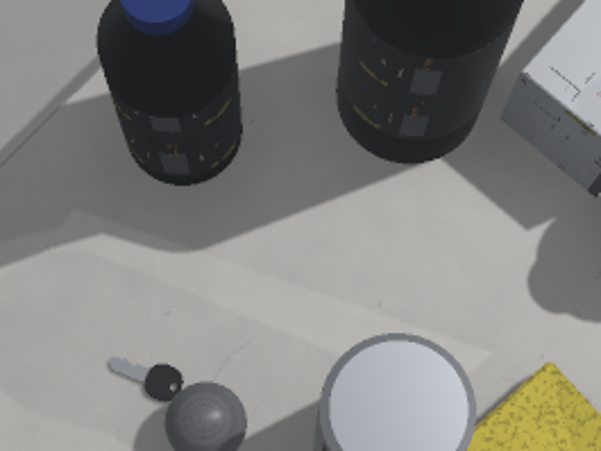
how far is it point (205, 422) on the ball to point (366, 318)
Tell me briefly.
Point (205, 422) on the ball and point (366, 318) are 0.105 meters apart.

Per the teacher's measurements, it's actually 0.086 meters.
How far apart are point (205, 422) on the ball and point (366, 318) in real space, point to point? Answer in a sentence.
A string stretched from point (205, 422) on the ball to point (366, 318) would measure 0.086 meters.

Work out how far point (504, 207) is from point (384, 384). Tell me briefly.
Between point (504, 207) and point (384, 384), the distance is 0.147 meters.

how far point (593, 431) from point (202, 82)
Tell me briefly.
The Euclidean distance from point (593, 431) to point (202, 82) measures 0.206 meters.

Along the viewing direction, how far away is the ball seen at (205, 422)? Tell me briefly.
The depth of the ball seen at (205, 422) is 0.574 meters.

